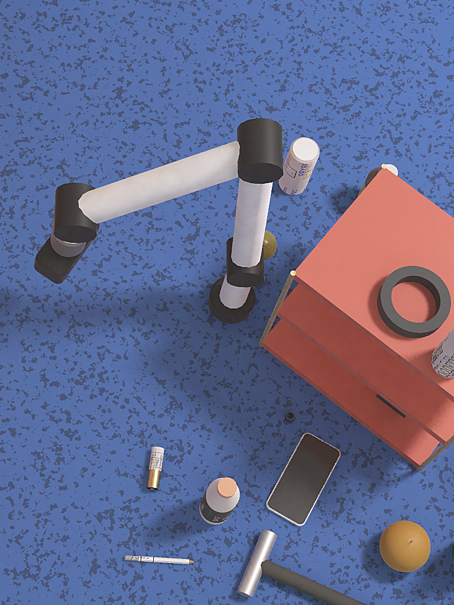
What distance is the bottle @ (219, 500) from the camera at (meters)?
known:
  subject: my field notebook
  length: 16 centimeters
1.92 metres
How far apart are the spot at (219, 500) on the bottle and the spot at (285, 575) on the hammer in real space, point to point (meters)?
0.19 metres
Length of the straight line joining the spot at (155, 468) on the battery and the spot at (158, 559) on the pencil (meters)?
0.15 metres
